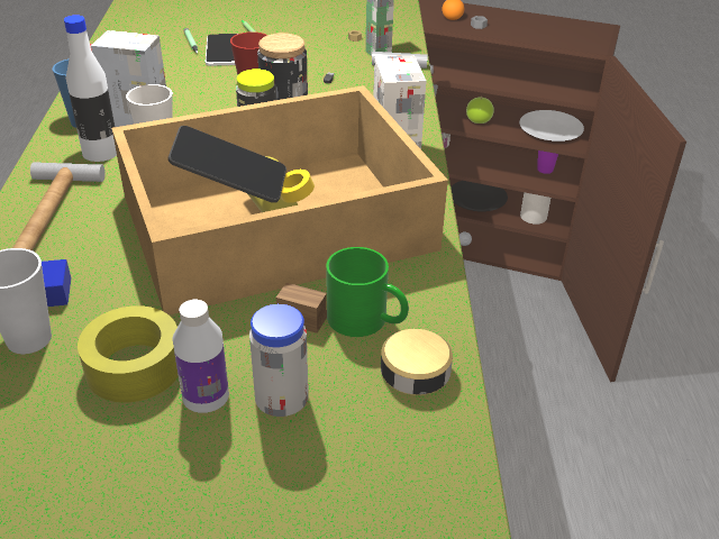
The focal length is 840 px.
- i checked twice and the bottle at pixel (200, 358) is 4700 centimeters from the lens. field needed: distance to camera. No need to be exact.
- I think there's been a mix-up: it looks like 91 centimeters, not 4700 centimeters.
